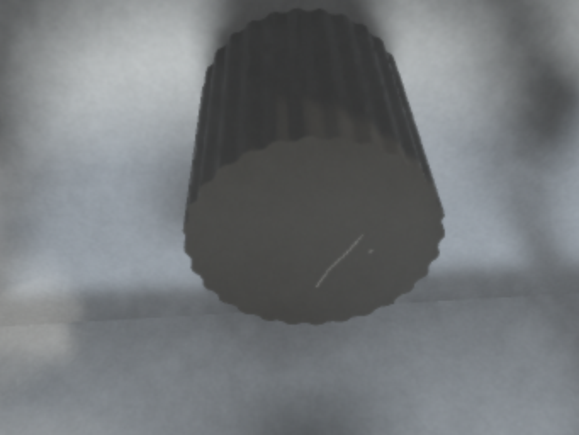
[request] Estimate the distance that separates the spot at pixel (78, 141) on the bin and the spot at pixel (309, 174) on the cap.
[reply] 4.2 centimeters.
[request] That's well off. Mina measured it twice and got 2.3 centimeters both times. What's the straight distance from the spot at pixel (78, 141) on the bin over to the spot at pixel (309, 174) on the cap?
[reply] 2.3 centimeters.
